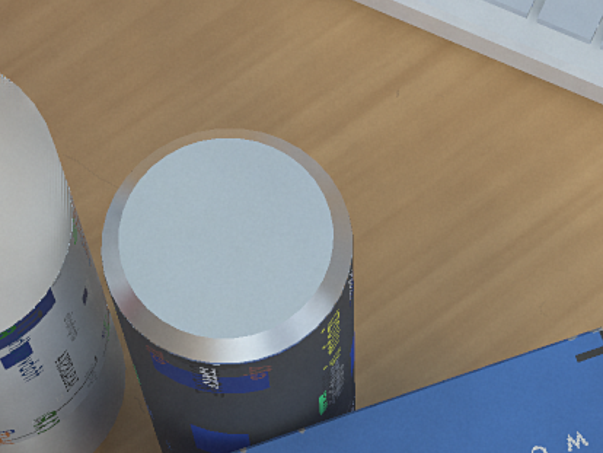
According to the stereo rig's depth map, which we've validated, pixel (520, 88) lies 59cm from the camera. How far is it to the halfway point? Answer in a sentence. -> That comes to 29.5cm.
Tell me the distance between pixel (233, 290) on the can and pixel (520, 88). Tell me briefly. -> 17.6cm
